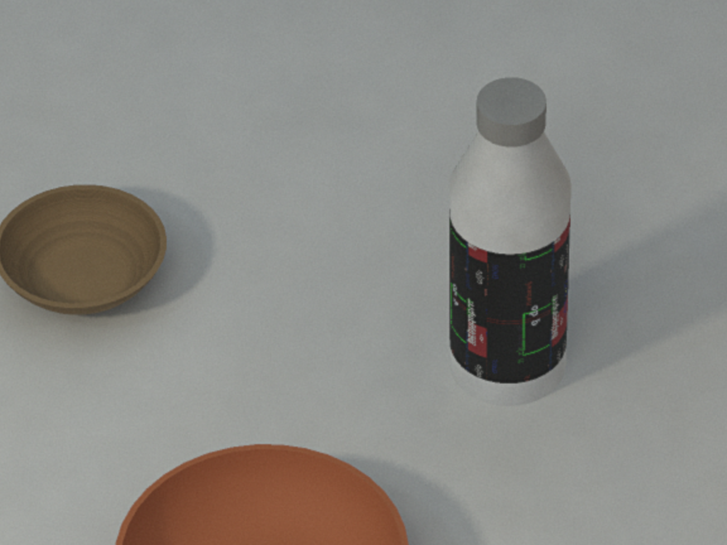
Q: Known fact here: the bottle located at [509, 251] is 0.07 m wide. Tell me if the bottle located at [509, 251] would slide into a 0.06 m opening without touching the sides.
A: Nope
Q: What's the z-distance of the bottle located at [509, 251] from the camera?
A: Approximately 2.29 m
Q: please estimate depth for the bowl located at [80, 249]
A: Approximately 2.48 m
